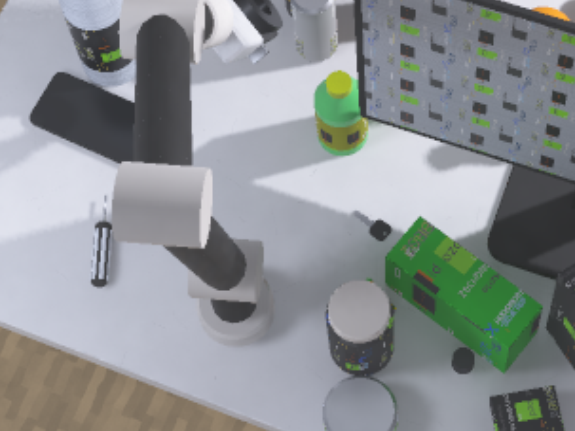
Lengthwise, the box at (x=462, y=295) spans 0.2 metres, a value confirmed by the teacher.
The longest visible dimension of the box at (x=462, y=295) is 0.2 metres.
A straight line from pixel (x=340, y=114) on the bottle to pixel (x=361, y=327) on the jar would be 0.3 metres long.
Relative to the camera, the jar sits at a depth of 2.1 metres.
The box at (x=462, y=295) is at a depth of 2.2 metres.
